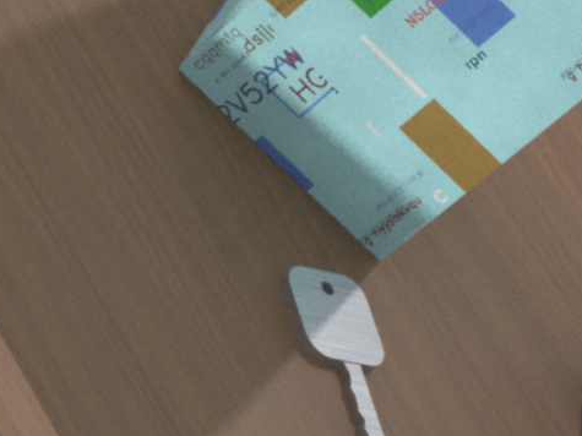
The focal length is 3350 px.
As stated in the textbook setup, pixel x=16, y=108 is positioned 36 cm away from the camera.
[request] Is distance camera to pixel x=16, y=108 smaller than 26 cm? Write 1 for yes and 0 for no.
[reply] 0
